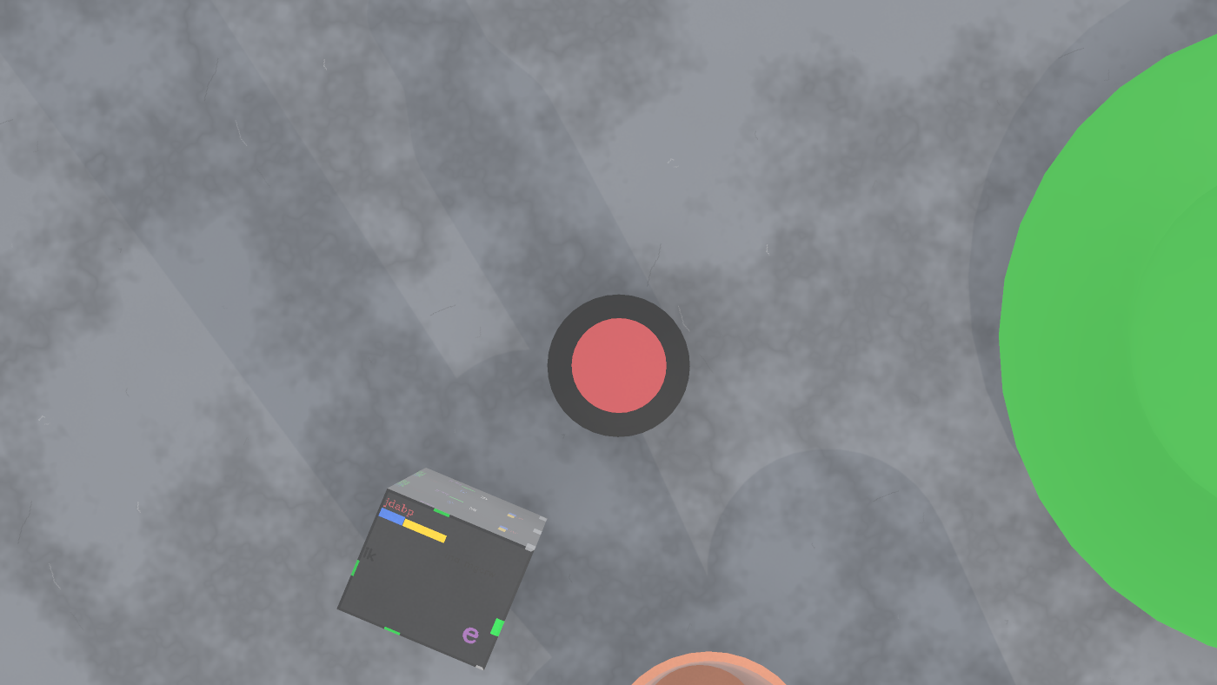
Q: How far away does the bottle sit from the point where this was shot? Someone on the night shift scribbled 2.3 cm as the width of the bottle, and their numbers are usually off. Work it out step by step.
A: Physical size ≈ 4.6 cm
Endpoints: (568, 315), (669, 416)
Size in the image = √((669 - 568)² + (416 - 315)²) = 143 px
Focal length ≈ 2980 px
Distance = focal length · physical size / size in the image = 2980 · 4.6 / 143 = 95.9 cm
